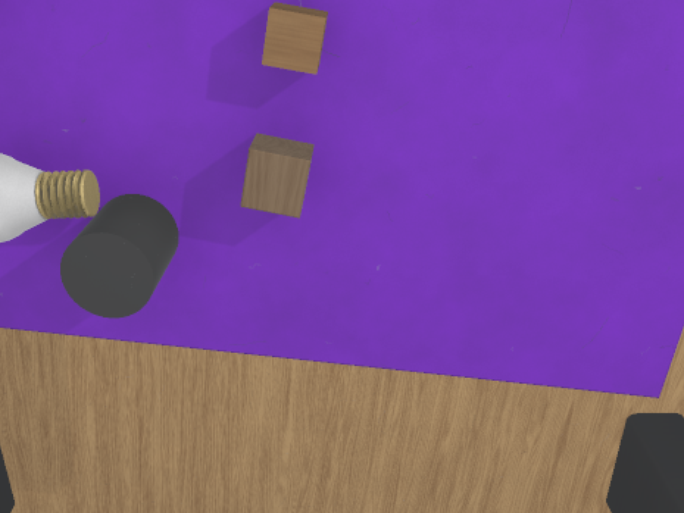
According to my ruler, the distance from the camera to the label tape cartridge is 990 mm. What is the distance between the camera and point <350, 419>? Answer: 1321 mm
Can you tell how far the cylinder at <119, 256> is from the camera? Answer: 377 mm
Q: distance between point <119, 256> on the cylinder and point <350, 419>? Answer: 995 mm
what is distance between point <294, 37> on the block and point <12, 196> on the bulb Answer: 165 mm
